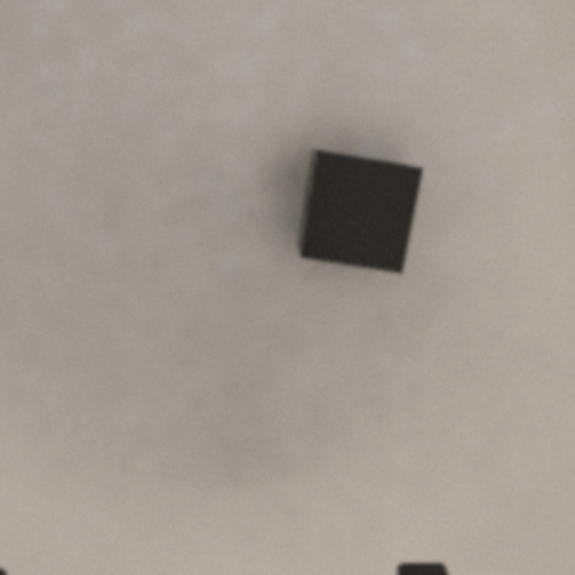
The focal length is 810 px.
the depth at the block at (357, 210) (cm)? 19.9 cm
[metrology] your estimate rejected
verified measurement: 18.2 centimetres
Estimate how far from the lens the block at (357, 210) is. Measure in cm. 18.2 cm
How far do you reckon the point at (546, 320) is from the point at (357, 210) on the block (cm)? 6.5 cm
